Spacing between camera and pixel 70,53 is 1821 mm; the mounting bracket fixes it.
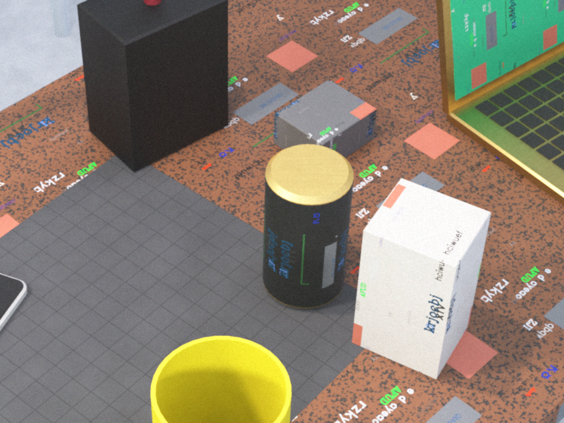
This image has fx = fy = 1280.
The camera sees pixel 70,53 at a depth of 1821 mm.
